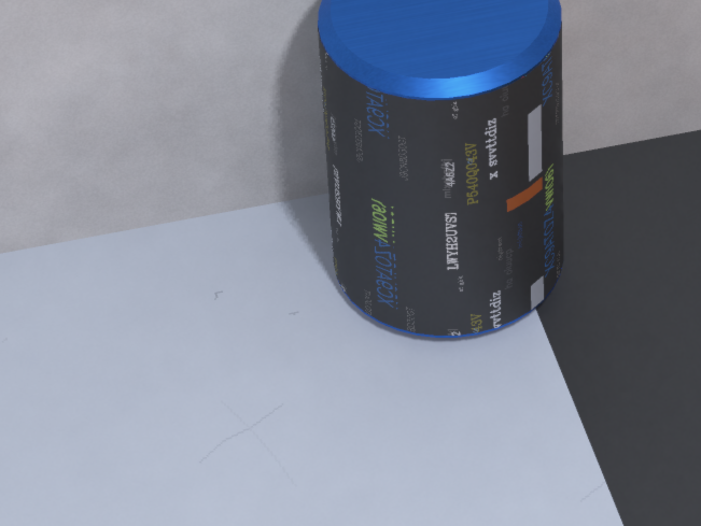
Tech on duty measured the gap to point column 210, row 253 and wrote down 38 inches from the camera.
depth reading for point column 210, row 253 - 38 inches
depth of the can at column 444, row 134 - 35 inches
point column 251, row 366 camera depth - 36.9 inches
